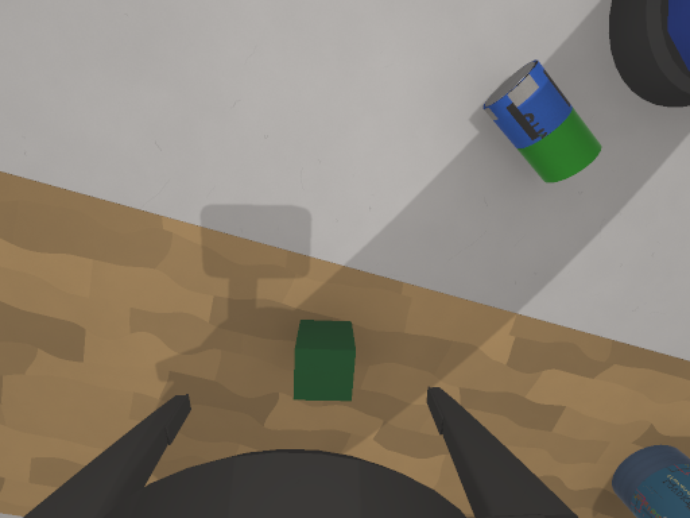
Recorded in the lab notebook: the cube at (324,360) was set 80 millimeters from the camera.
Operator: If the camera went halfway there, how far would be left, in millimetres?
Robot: 40 millimeters
